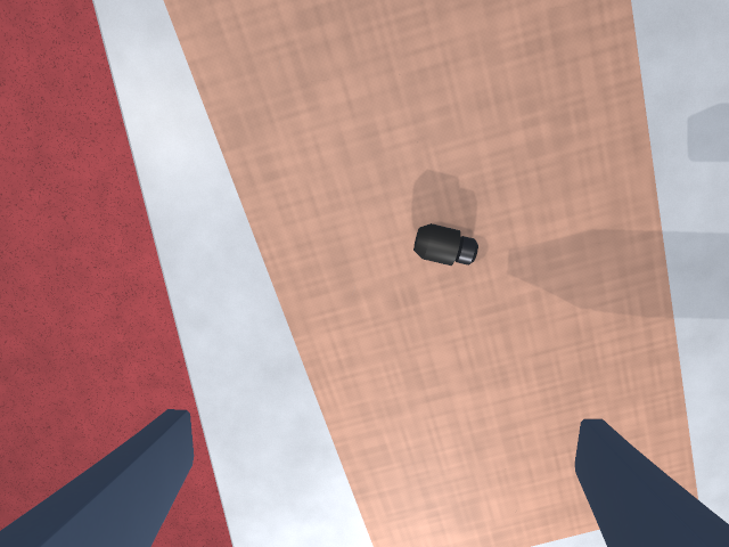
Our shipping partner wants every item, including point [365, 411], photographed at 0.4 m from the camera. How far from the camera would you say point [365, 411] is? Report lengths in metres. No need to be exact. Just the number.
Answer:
0.38
